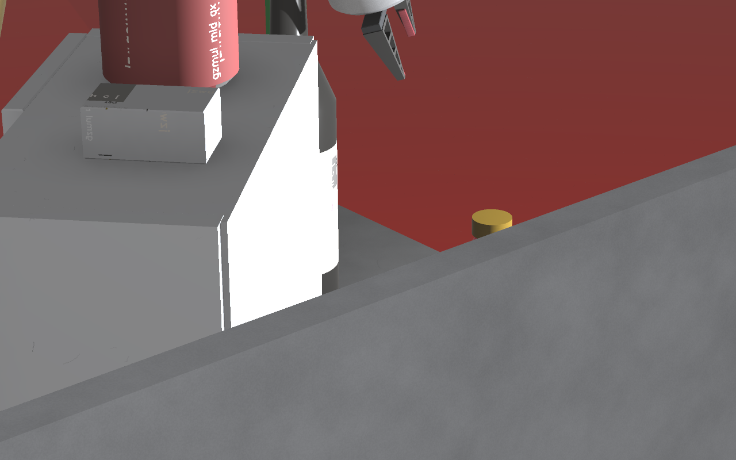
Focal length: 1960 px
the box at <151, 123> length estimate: 3.2 inches
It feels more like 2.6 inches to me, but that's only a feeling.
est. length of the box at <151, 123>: 3.2 inches
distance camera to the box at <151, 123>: 43.8 inches
